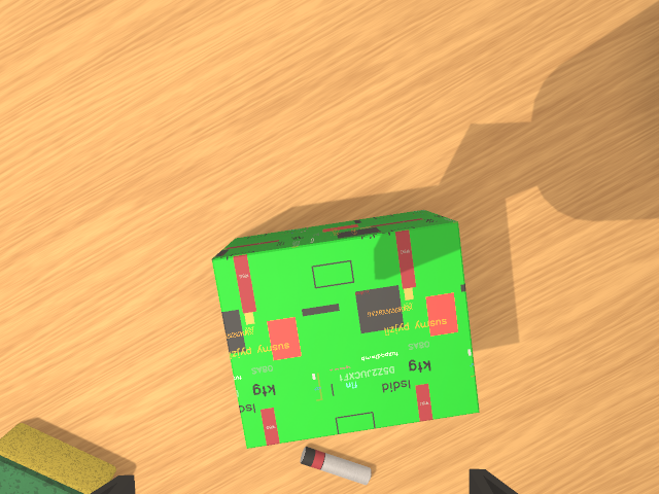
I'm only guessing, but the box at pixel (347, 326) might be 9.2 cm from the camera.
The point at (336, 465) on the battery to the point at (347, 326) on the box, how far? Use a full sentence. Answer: The distance from the point at (336, 465) on the battery to the point at (347, 326) on the box is 12.6 cm.
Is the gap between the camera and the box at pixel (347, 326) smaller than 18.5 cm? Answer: No.
